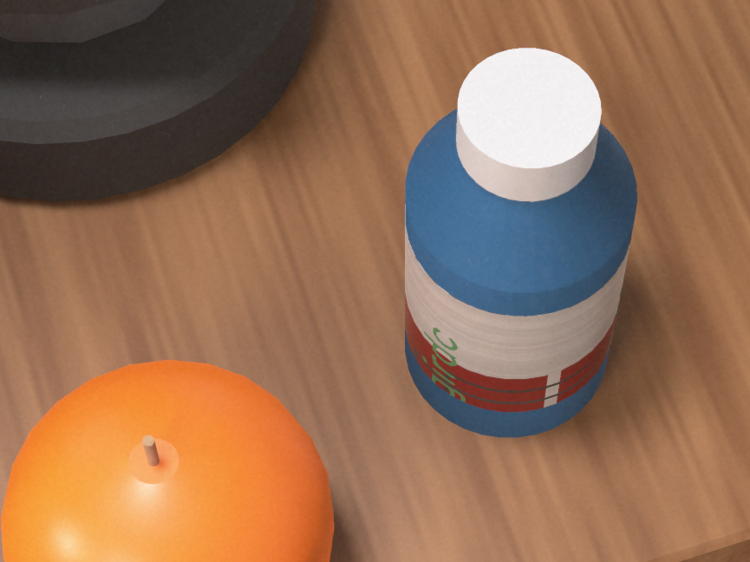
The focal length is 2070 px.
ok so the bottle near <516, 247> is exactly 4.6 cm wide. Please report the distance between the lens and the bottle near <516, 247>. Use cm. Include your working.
Physical size ≈ 4.6 cm, as given
Edges: (405, 242), (629, 242)
Size in pixels = 629 - 405 = 224 px
Distance from the camera = focal length · physical size / size in pixels = 2070 · 4.6 / 224 = 42.5 cm
